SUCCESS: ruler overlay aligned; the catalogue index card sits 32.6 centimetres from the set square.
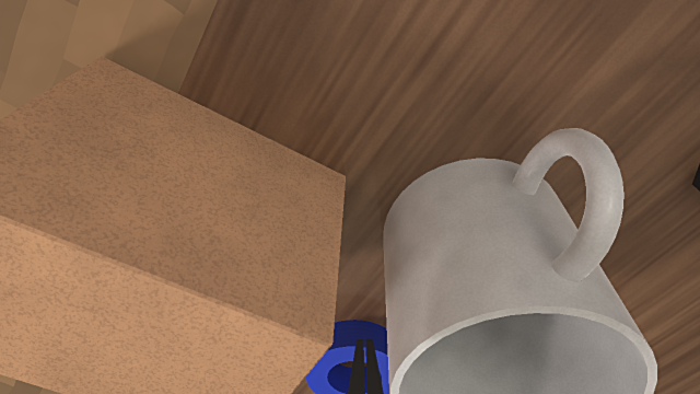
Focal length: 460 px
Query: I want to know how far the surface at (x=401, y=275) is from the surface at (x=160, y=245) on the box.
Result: 9 centimetres.
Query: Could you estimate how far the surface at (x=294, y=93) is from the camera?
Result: 19.7 centimetres.
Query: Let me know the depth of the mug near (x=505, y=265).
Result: 15.2 centimetres.
